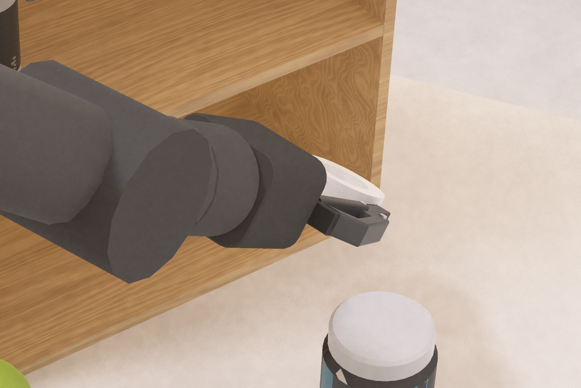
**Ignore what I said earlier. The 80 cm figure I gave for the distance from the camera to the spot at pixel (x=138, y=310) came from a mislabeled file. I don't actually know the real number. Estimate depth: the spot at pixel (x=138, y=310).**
Approx. 132 cm

